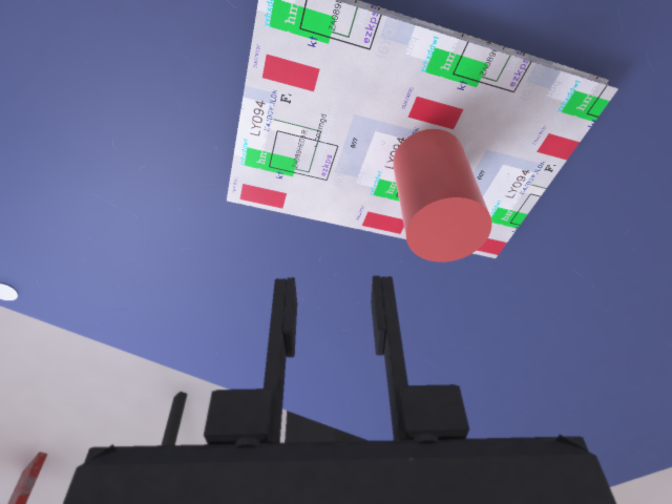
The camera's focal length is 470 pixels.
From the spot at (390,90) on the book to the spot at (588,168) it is 16.1 cm.
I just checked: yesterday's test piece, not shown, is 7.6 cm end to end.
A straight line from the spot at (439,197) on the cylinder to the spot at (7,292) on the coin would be 38.4 cm long.
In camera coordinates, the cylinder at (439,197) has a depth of 24.2 cm.
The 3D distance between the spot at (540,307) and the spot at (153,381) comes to 154.5 cm.
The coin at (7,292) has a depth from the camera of 40.8 cm.
